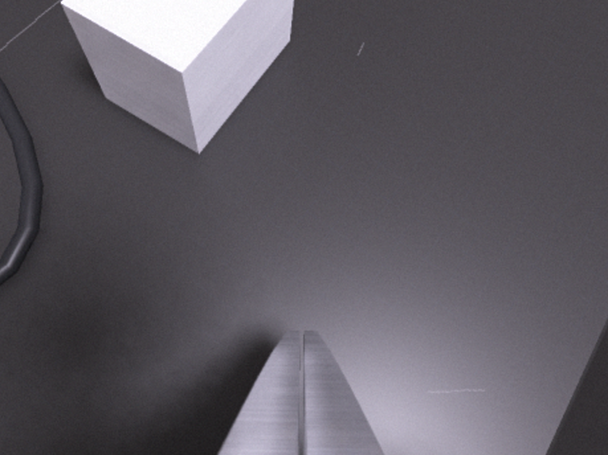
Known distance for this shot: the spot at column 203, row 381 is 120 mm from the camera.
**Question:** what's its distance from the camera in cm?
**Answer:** 12 cm

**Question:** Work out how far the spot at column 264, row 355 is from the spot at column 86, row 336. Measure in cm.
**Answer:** 4.3 cm

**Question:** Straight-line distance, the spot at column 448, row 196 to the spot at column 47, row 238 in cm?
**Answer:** 10.9 cm

